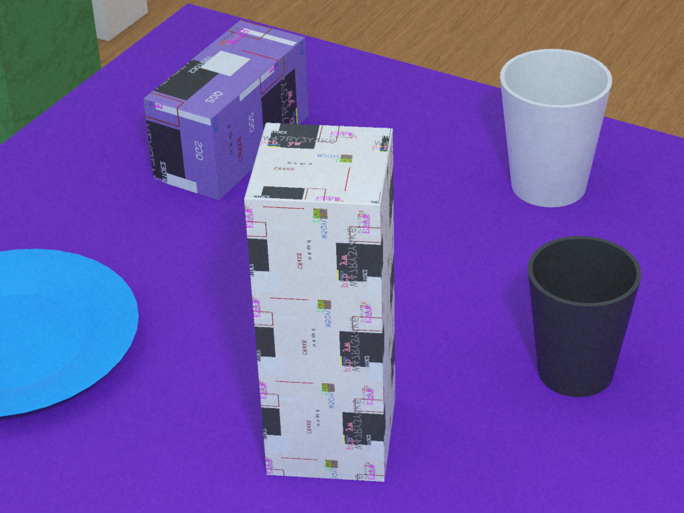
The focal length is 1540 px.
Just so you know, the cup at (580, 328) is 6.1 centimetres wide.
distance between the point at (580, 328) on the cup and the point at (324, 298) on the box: 18 centimetres
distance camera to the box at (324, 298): 83.8 centimetres
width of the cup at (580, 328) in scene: 6.1 centimetres
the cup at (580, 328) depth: 93.6 centimetres
